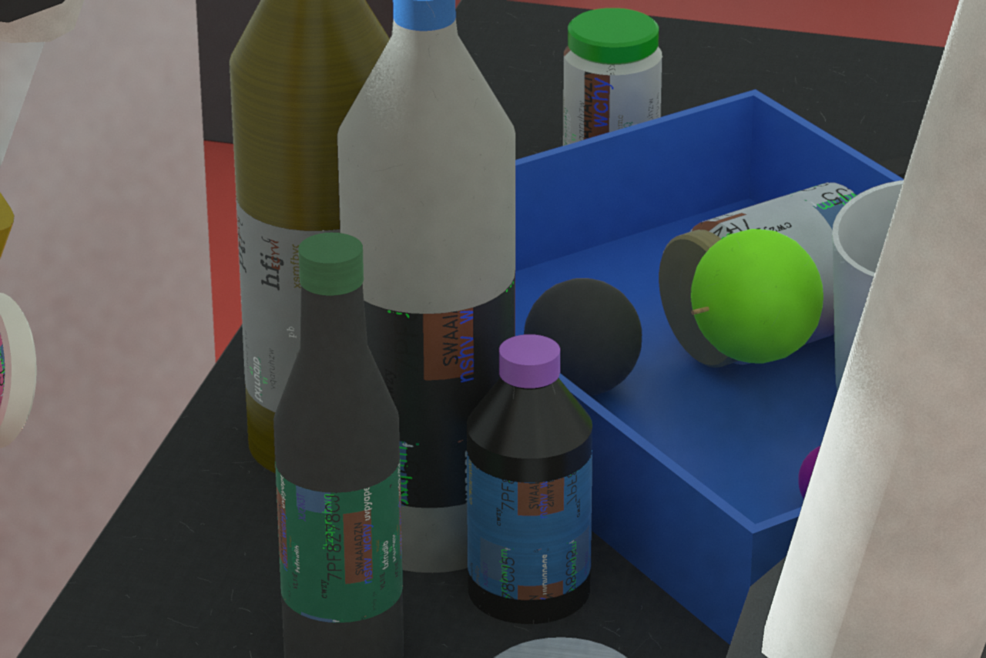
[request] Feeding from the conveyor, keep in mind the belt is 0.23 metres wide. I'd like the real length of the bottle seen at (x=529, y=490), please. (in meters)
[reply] 0.15
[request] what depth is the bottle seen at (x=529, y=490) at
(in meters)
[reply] 1.58
